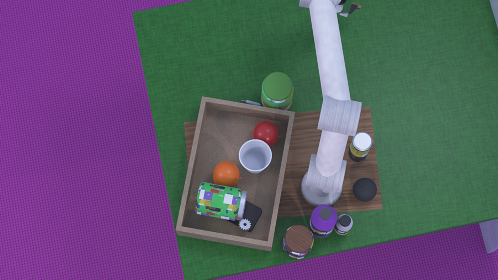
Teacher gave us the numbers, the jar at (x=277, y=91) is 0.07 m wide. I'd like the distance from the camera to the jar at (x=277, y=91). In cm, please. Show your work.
Physical size = 7.0 cm (your figure)
Edges: (261, 88), (293, 92)
Size in the image = sqrt((293 - 261)^2 + (92 - 88)^2) = 32 px
Focal length: about 1030 px
Distance = focal length * physical size / size in the image = 1030 * 7.0 / 32 = 225.3 cm
